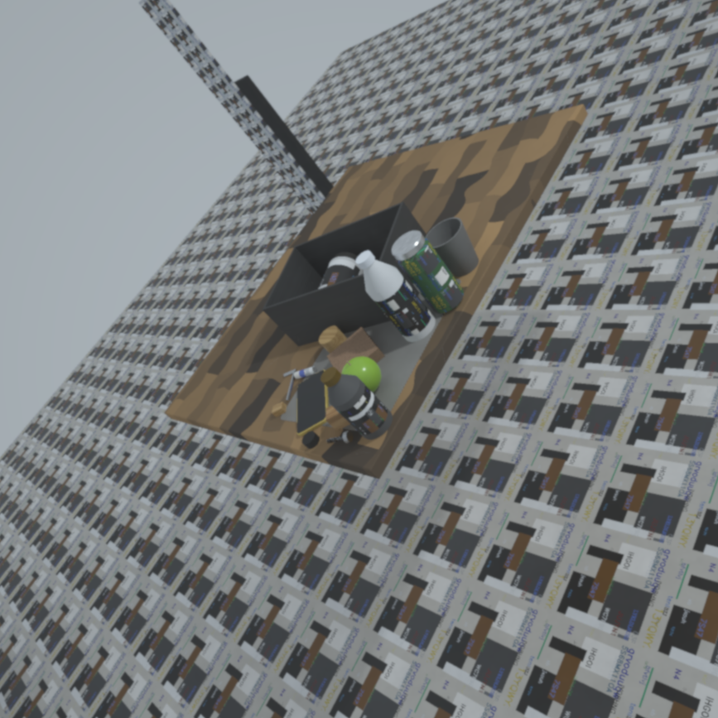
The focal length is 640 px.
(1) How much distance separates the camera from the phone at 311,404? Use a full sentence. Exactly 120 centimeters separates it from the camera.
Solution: The camera is separated from the phone at 311,404 by 120 centimeters.
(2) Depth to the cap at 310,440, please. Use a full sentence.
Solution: The distance from the camera to the cap at 310,440 is 112 centimeters.
